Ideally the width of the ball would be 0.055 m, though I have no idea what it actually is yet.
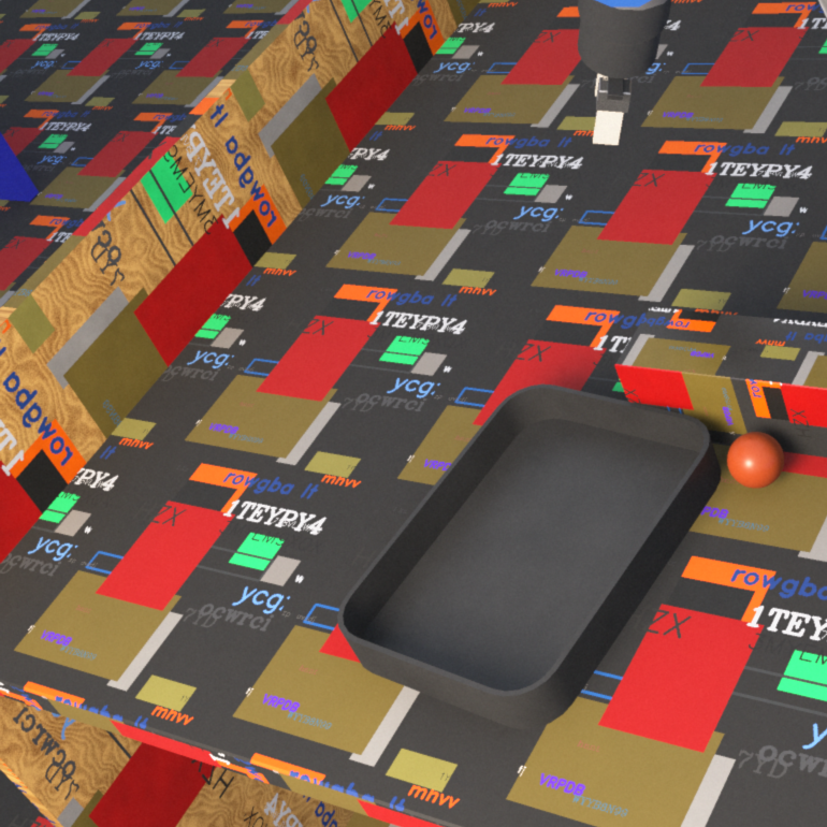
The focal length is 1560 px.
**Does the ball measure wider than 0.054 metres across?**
Nope

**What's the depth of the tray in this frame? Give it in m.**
1.211 metres

